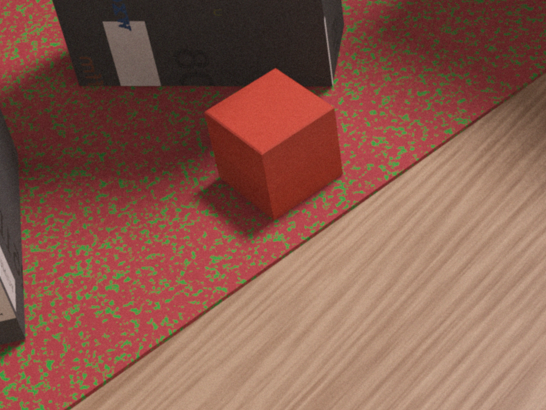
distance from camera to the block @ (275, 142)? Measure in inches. 13.8
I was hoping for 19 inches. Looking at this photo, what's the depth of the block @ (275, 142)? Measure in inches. 13.8
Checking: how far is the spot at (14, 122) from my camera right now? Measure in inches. 16.5
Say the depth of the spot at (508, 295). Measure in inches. 13.3
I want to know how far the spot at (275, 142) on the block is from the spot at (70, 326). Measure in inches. 3.2
